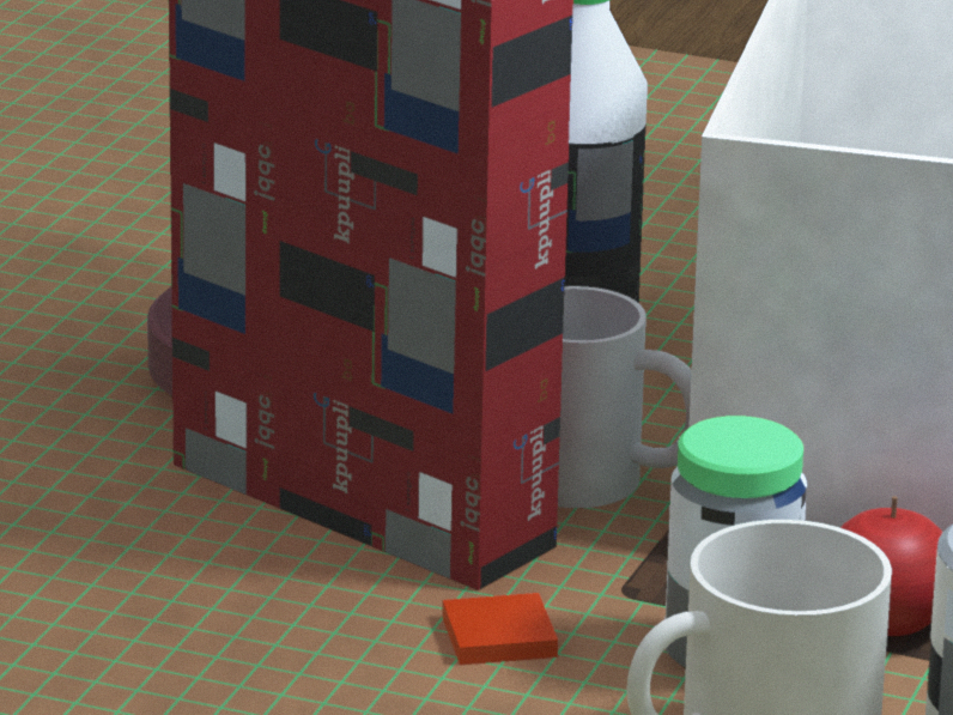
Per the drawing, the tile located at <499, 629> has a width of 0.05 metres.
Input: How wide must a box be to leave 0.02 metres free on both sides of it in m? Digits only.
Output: 0.09
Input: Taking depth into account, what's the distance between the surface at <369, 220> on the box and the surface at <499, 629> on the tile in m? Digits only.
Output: 0.21
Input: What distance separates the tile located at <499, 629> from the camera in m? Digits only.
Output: 2
